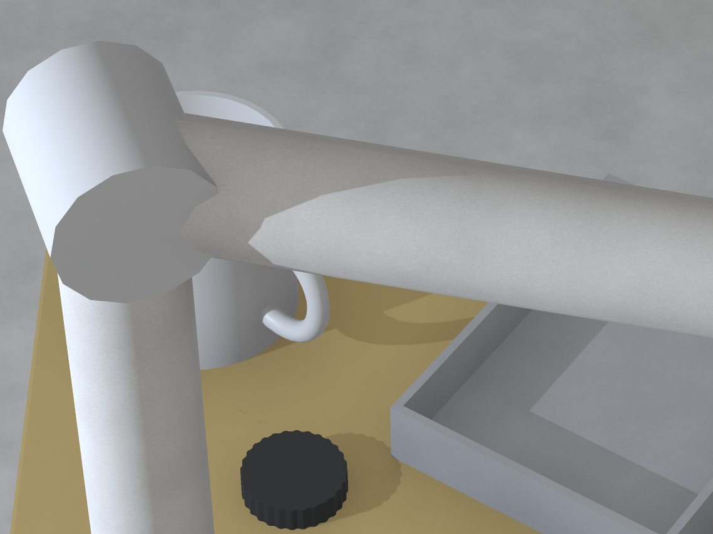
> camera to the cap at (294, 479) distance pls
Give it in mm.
1362
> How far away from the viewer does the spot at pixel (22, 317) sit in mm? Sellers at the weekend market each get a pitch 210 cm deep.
2675
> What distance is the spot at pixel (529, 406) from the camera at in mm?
1402
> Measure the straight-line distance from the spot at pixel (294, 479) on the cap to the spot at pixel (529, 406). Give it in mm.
114
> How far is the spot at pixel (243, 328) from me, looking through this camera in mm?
1415
